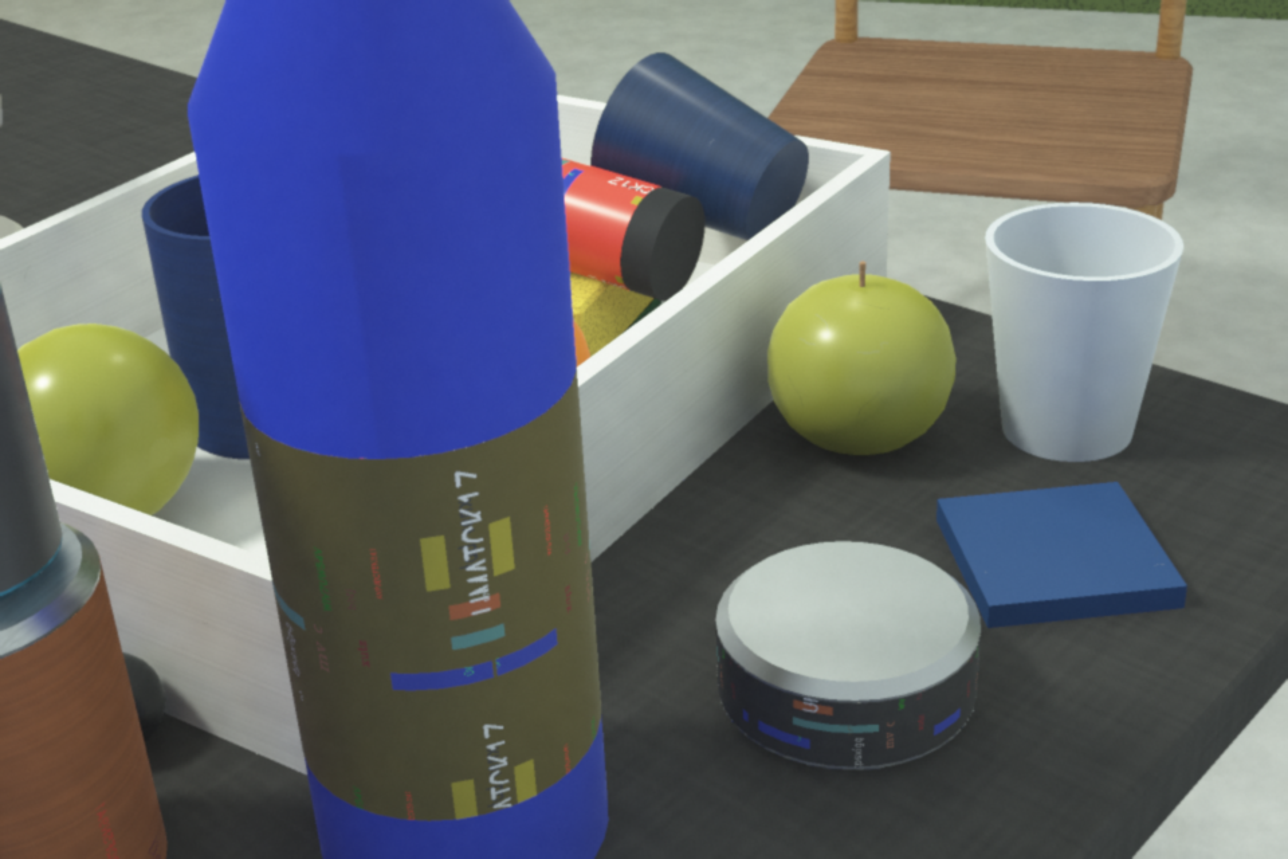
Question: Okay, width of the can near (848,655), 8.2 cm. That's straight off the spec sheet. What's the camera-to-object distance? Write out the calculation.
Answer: True span = 8.2 cm, as given
Endpoints: (717, 656), (978, 656)
Span in the image = 978 - 717 = 261 px
Focal length ≈ 1740 px
Distance = focal length * true span / span in the image = 1740 * 8.2 / 261 = 54.7 cm
